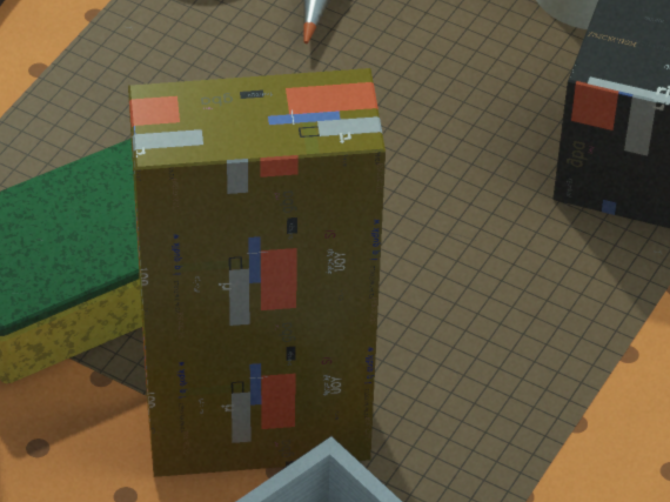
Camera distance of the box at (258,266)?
About 35.5 in from the camera.
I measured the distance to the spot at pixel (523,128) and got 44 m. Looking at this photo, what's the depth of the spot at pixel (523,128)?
Roughly 44 in. The 44 m figure must have the wrong number or unit.
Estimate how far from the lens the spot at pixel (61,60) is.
Approximately 45 in.
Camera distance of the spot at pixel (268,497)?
It's roughly 36.4 in from the lens.
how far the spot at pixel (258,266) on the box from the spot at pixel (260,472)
Looks like 4.8 in.
